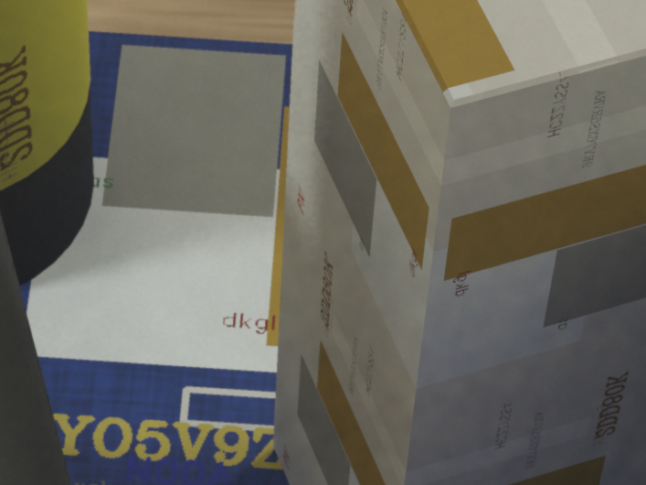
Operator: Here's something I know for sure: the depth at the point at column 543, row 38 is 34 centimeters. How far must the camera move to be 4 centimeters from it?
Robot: It works out to 30 centimeters.
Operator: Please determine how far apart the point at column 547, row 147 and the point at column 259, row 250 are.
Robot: 17 centimeters
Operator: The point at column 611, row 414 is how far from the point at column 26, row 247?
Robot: I get 13 centimeters.
